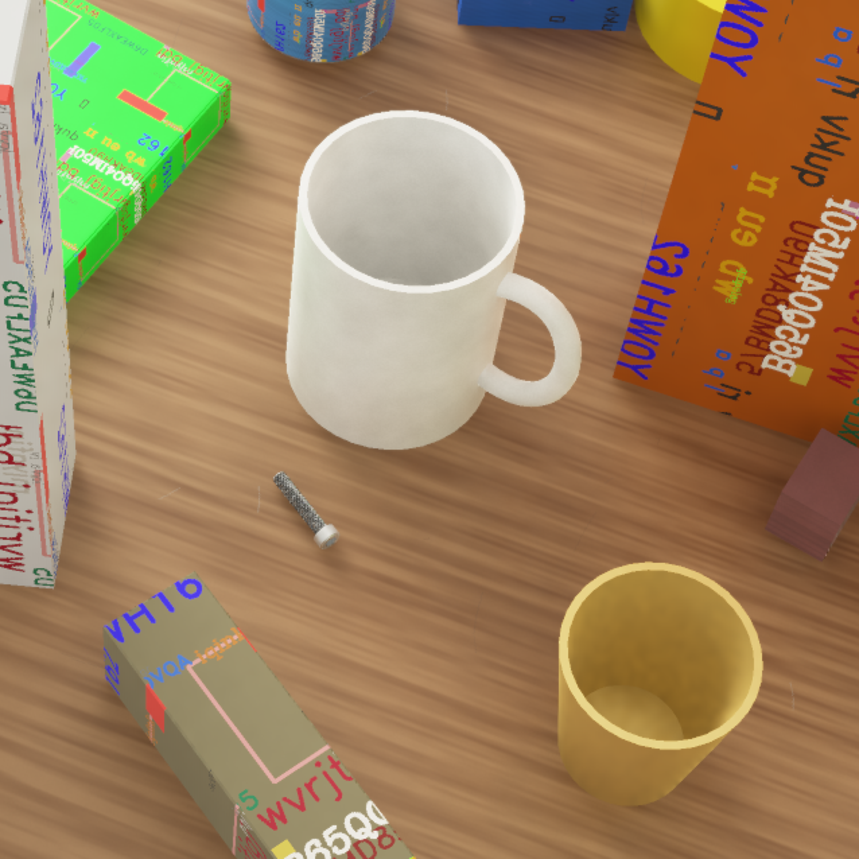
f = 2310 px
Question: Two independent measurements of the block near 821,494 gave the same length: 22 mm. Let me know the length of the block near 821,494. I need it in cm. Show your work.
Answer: Physical size = 2.2 cm (from the question)
There's nothing to calculate: the length is 2.2 cm.
